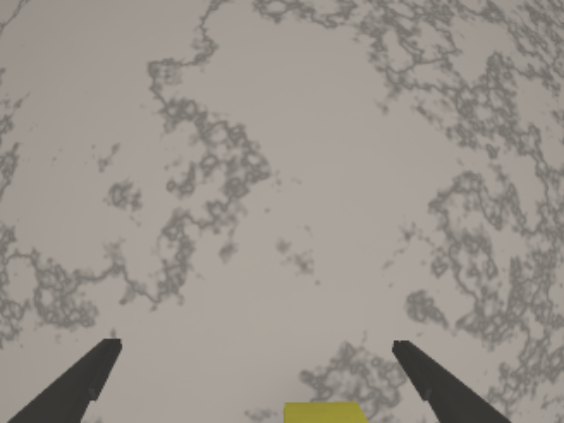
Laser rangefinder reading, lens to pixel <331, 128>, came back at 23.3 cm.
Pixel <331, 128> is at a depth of 23.3 cm.
